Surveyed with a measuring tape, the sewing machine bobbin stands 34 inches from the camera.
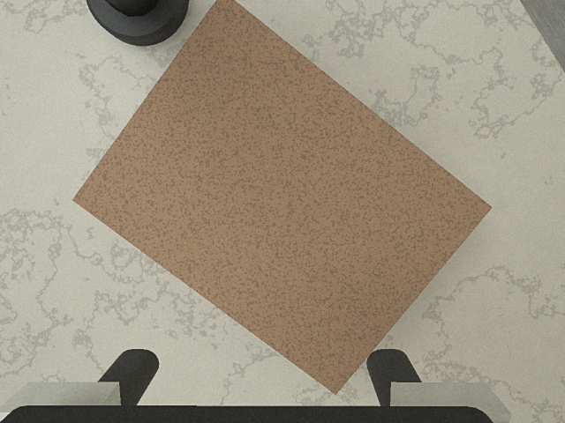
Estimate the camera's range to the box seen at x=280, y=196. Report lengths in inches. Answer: Approximately 12.1 inches.
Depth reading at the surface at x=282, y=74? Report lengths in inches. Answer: Approximately 11.7 inches.
